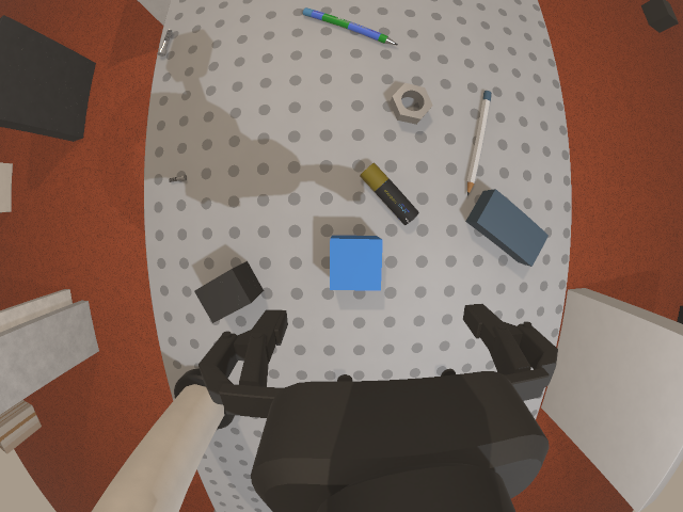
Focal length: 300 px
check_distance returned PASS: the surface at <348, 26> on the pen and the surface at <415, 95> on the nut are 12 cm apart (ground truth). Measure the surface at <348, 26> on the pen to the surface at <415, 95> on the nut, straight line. You said it's 12 cm.
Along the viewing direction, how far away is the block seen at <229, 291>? The camera is 28 cm from the block seen at <229, 291>.
